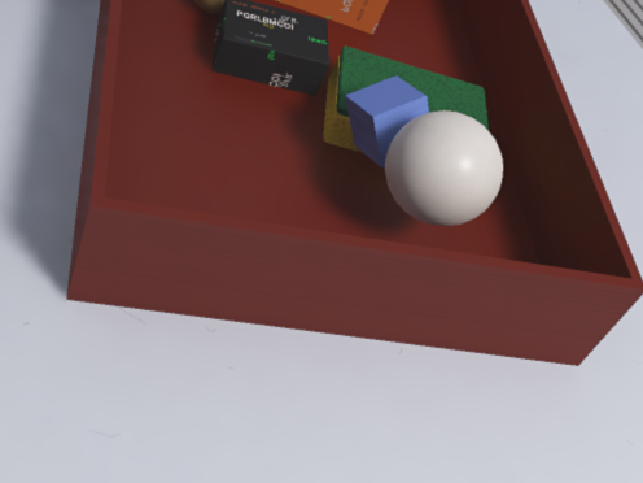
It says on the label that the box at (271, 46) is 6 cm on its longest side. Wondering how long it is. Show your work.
True size ≈ 6.0 cm (as stated)
No estimate is needed, so the answer is 6.0 cm.
